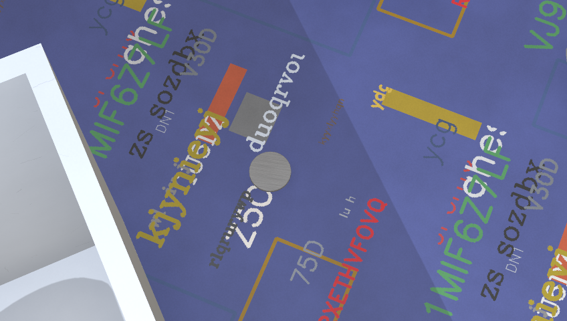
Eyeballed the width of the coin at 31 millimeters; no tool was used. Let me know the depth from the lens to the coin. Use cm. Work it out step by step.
True size ≈ 2.3 cm
Edges: (249, 171), (290, 171)
Size in pixels = 290 − 249 = 41 px
Focal length ≈ 1120 px
Depth = focal length × true size ÷ size in pixels = 1120 × 2.3 ÷ 41 = 62.8 cm
